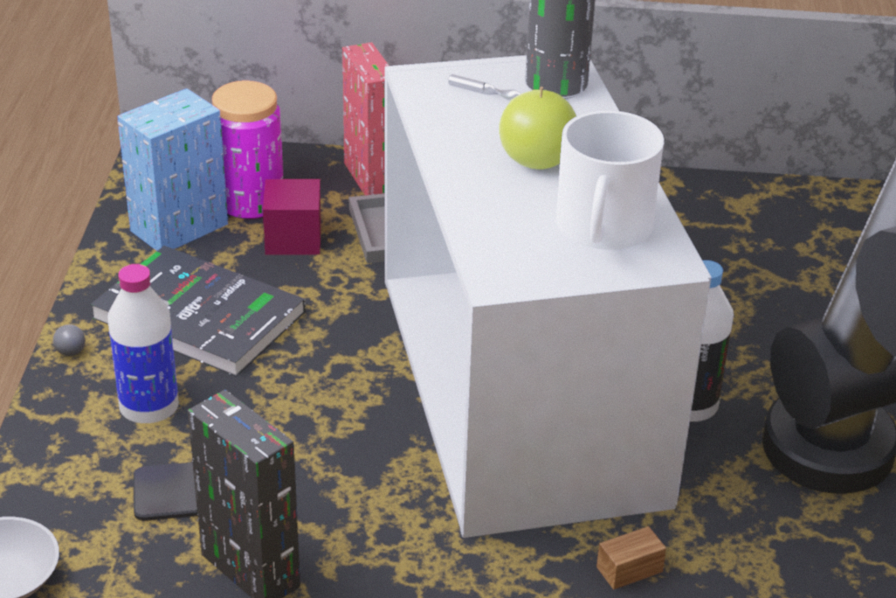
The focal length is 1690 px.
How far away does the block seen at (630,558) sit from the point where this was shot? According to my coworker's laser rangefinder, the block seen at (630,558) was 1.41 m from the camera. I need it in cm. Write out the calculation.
Depth = 141.0 cm (as stated)
So the depth is 141.0 cm.
